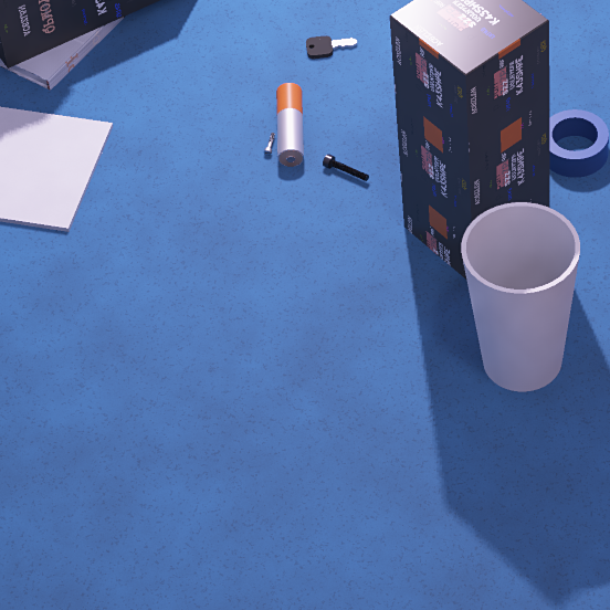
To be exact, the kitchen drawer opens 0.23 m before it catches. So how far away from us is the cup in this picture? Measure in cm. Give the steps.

Actual span ≈ 6.6 cm
Endpoints: (472, 306), (574, 286)
Apparent span = √((574 − 472)² + (306 − 286)²) = 104 px
Focal length ≈ 2530 px
Distance from the camera = focal length × actual span / apparent span = 2530 × 6.6 / 104 = 160.6 cm
